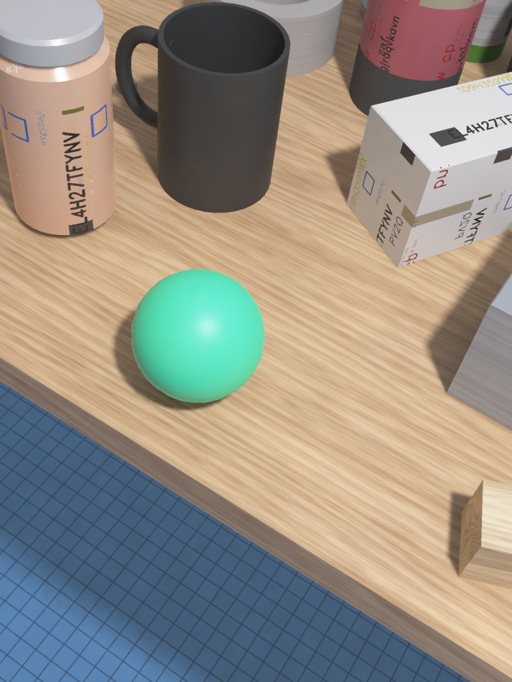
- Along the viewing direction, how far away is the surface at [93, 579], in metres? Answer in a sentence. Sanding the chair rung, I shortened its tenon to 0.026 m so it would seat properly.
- The z-distance from the camera to the surface at [93, 579] is 1.131 m.
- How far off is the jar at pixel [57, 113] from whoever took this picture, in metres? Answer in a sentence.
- Relative to the camera, the jar at pixel [57, 113] sits at a depth of 0.414 m.
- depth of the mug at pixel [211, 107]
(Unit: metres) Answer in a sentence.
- Along the camera's viewing axis, the mug at pixel [211, 107] is 0.452 m out.
